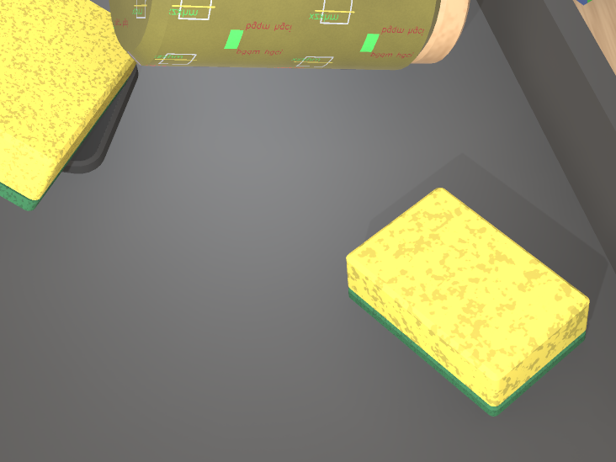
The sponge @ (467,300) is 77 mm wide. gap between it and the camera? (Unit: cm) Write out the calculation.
Real size = 7.7 cm, as given
Edge pixels: (417, 355), (513, 241)
Size in pixels = √((513 − 417)² + (355 − 241)²) = 149 px
Focal length ≈ 1560 px
Distance from the camera = focal length × real size ÷ size in pixels = 1560 × 7.7 ÷ 149 = 80.6 cm
